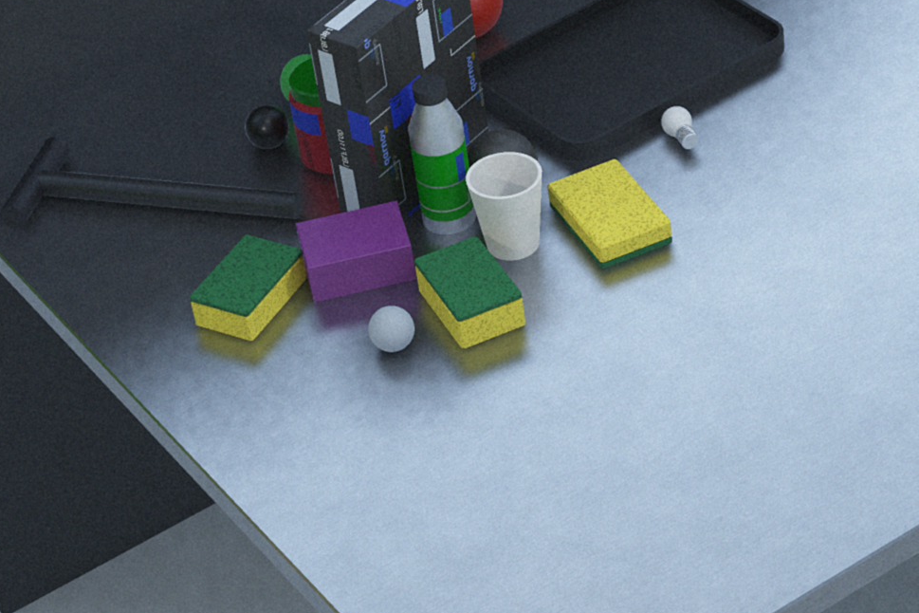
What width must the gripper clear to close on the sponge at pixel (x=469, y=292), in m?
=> 0.07
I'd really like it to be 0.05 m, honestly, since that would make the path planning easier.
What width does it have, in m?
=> 0.07
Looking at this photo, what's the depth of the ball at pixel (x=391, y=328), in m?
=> 2.37
